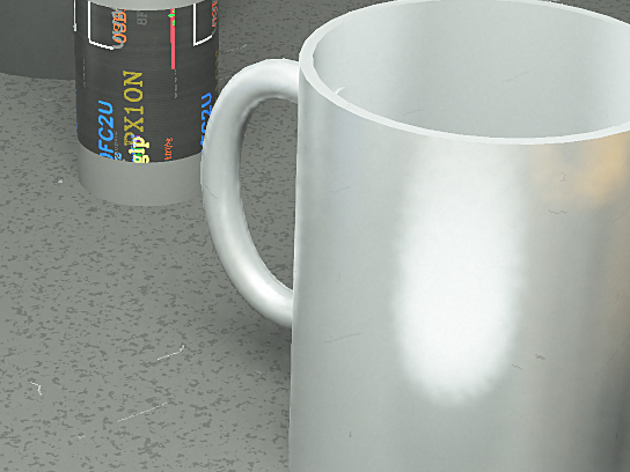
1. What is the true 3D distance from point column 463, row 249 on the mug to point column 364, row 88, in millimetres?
About 75 mm.
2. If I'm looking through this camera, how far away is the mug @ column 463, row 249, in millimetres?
About 422 mm.
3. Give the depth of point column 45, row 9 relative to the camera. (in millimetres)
About 692 mm.
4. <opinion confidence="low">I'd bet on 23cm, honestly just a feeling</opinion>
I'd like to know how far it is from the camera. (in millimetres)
About 692 mm.
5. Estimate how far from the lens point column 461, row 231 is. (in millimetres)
About 421 mm.
